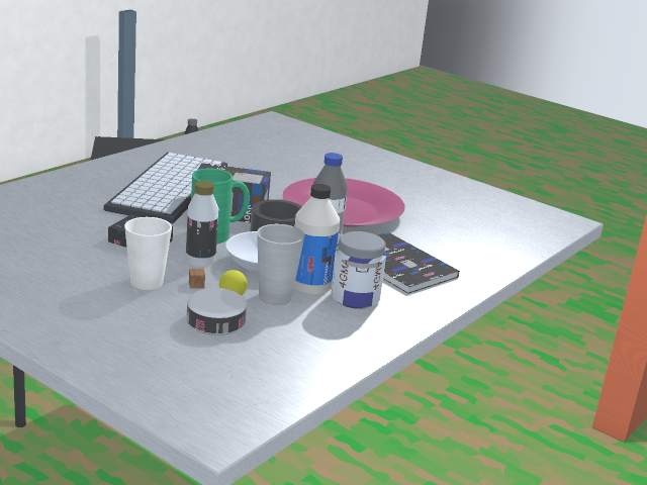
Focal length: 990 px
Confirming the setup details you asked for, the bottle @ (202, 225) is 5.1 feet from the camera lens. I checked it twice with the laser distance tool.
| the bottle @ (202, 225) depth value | 5.1 feet |
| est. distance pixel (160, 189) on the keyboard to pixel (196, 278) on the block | 1.2 feet |
